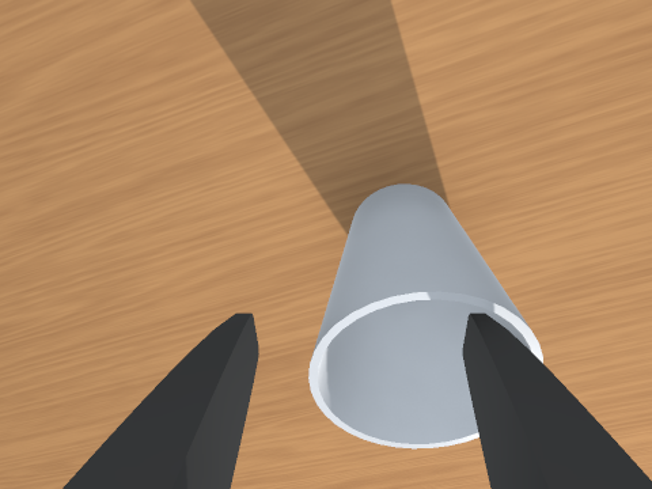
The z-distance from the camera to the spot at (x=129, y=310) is 0.27m.
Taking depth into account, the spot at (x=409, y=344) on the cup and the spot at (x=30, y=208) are 0.21m apart.
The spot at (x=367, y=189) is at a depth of 0.212m.
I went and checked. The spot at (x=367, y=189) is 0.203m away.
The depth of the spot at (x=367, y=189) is 0.203m.
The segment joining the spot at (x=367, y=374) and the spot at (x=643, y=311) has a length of 0.179m.
